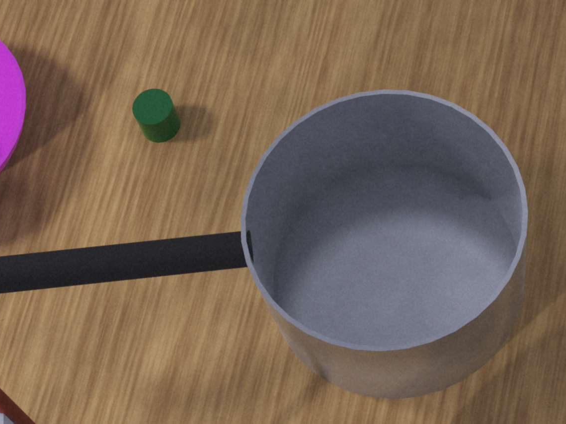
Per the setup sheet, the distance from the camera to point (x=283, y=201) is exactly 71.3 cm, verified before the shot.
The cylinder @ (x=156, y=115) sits 75 cm from the camera.
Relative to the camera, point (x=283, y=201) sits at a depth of 71.3 cm.
